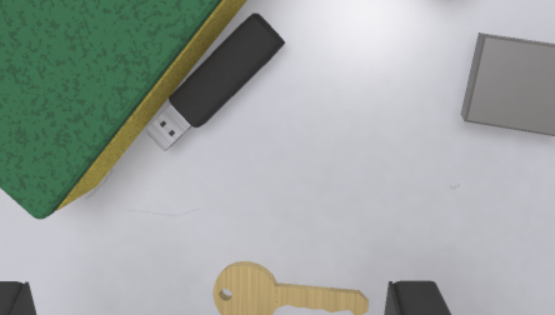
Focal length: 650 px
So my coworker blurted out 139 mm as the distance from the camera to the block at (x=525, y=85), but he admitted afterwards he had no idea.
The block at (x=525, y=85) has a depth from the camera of 161 mm.
